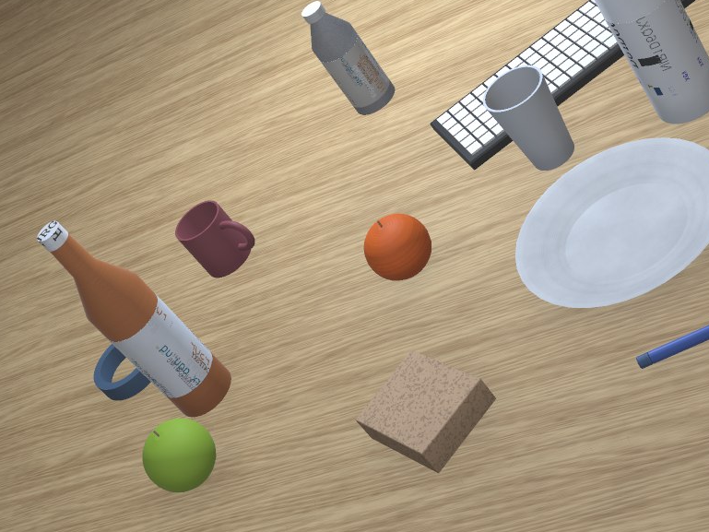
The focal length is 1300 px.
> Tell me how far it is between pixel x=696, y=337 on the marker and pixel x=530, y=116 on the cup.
35.2 cm
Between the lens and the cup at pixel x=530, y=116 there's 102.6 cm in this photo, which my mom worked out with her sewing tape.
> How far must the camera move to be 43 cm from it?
59.6 cm
